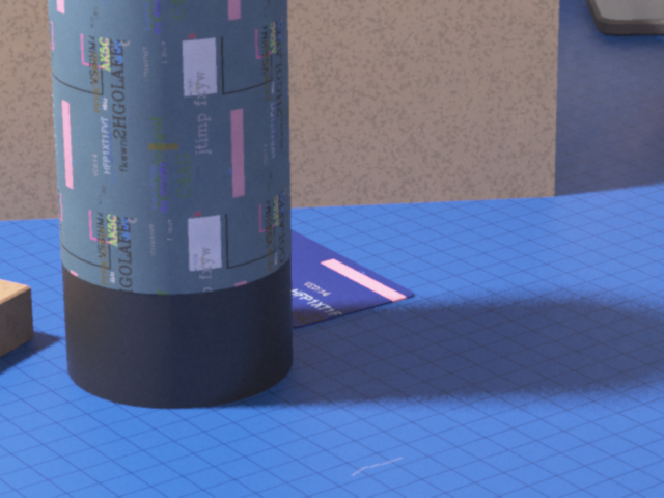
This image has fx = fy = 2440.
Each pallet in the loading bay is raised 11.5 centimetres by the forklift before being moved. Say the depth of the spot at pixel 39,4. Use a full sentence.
The spot at pixel 39,4 has a depth from the camera of 92.4 centimetres.
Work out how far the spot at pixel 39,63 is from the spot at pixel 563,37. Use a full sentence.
Measured point to point, the spot at pixel 39,63 and the spot at pixel 563,37 are 34 centimetres apart.
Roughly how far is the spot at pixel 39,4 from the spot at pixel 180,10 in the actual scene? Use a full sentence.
As the crow flies, the spot at pixel 39,4 to the spot at pixel 180,10 is 19.6 centimetres.
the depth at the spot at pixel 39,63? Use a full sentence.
The camera sees the spot at pixel 39,63 at a depth of 93.2 centimetres.
